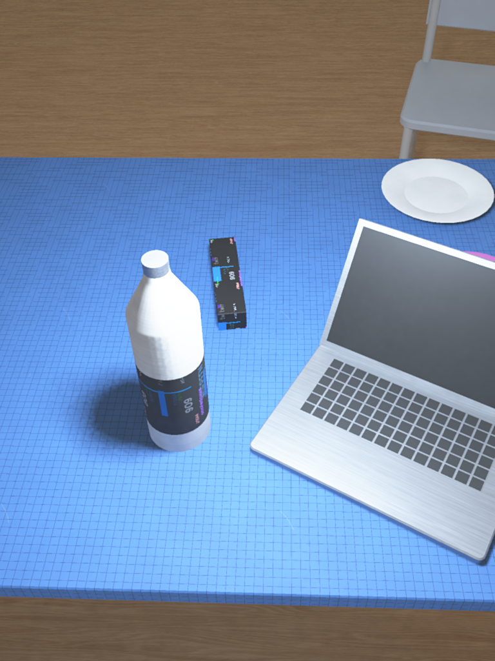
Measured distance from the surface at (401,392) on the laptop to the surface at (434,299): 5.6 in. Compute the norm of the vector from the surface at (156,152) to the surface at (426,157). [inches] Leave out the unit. 42
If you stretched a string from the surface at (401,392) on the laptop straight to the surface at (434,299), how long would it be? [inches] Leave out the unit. 5.6
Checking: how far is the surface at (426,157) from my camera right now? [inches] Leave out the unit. 107
